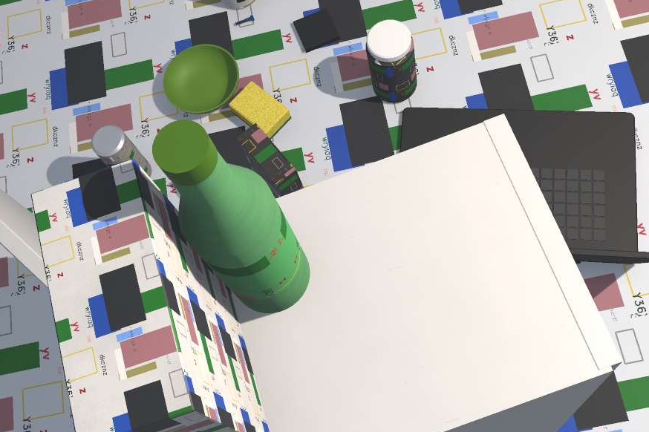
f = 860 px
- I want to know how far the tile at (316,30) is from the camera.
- 145.7 cm
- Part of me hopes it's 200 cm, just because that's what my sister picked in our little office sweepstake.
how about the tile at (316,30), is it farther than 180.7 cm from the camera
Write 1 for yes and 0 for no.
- 0
